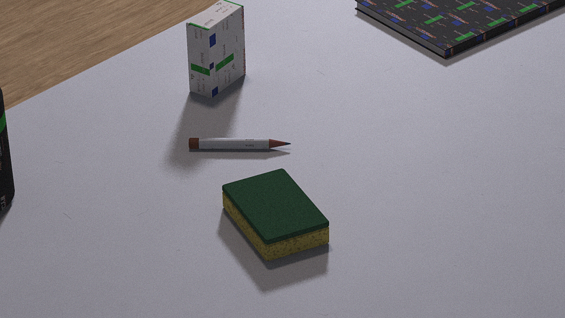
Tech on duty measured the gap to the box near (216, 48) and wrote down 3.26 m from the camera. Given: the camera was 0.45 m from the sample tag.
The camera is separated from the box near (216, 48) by 3.26 m.
